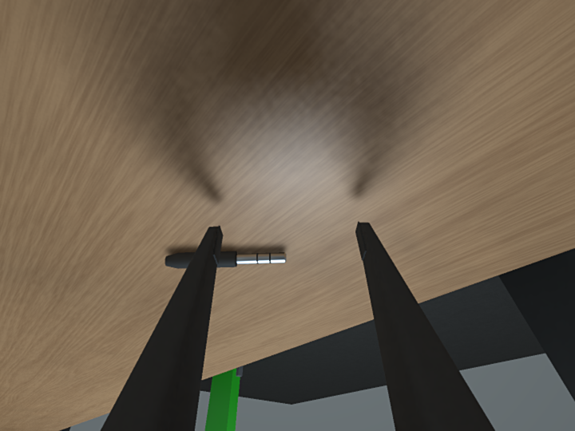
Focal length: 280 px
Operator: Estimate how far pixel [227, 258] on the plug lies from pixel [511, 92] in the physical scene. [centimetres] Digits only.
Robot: 14.9
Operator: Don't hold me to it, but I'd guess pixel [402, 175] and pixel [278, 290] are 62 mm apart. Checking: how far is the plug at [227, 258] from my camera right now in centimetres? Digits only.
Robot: 16.1
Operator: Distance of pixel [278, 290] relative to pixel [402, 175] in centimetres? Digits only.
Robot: 12.4
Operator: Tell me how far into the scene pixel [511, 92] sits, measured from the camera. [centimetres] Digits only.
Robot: 10
